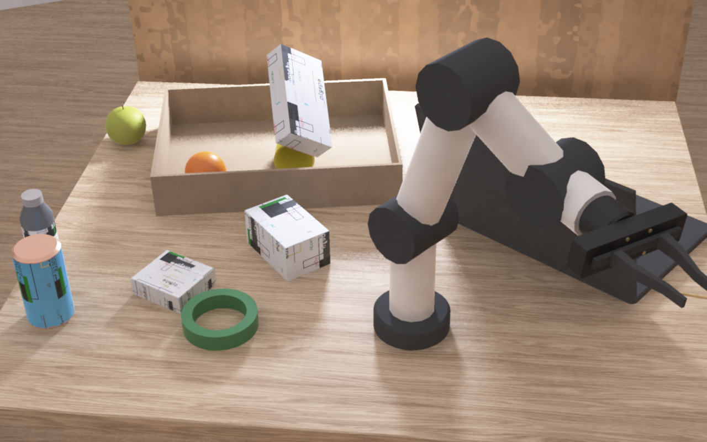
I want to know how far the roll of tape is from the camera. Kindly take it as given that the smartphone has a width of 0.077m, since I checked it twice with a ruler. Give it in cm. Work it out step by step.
True size ≈ 10.3 cm
Opposite edges: (182, 324), (257, 314)
Size in pixels = √((257 − 182)² + (324 − 314)²) = 76 px
Focal length ≈ 1070 px
Distance from the camera = focal length × true size / size in pixels = 1070 × 10.3 / 76 = 145.0 cm
